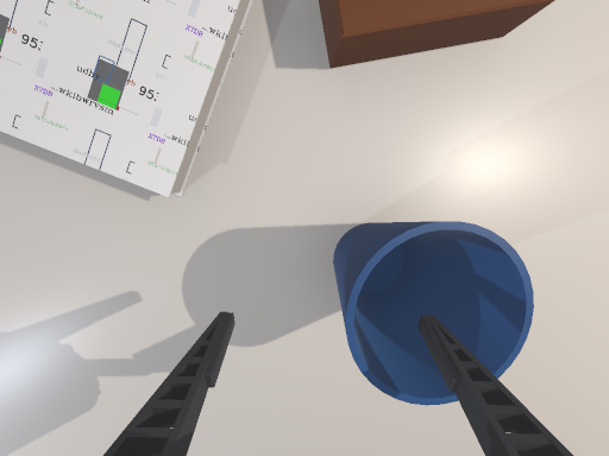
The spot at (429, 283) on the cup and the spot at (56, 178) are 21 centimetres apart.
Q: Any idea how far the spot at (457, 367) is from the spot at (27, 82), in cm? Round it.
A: approx. 21 centimetres
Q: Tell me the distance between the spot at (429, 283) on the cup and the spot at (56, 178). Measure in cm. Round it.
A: 21 centimetres
